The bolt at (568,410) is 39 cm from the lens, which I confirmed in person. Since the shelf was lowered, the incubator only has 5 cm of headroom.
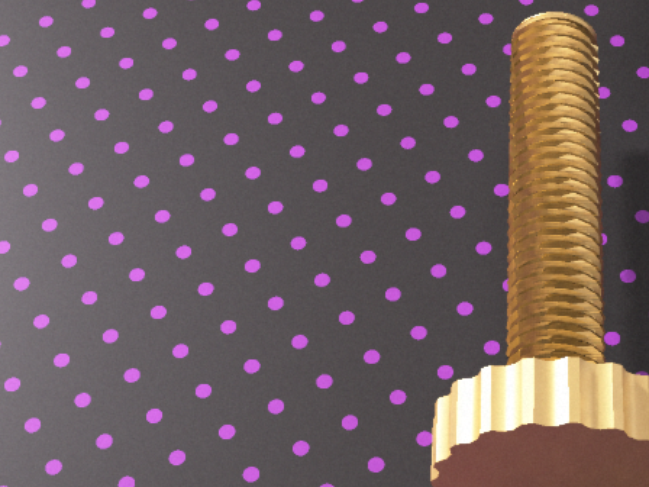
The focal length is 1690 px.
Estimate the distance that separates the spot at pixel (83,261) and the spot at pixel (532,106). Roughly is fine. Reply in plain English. The segment joining the spot at pixel (83,261) and the spot at pixel (532,106) has a length of 14 cm.
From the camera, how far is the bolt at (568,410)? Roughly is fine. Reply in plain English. The depth of the bolt at (568,410) is 39 cm.
